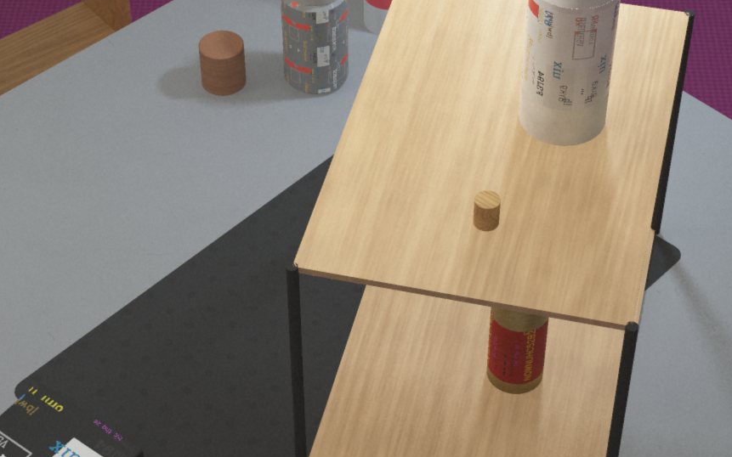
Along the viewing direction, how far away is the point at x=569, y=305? 1.41 metres
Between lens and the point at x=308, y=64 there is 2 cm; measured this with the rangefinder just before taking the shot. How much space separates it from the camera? 2 cm can't be right. It looks like about 2 metres.
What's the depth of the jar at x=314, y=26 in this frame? 1.96 metres
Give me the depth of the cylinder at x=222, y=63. 2 metres
